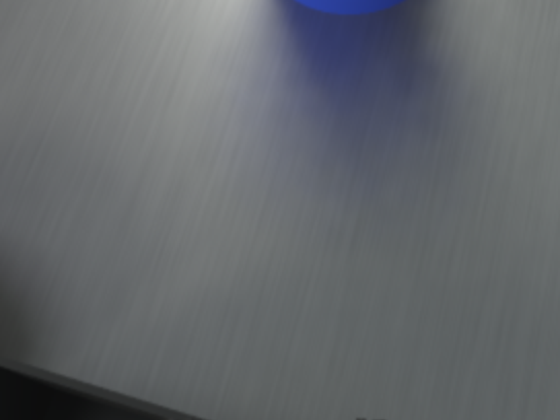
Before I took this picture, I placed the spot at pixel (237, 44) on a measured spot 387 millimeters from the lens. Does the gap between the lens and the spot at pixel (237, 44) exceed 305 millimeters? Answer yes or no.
Yes

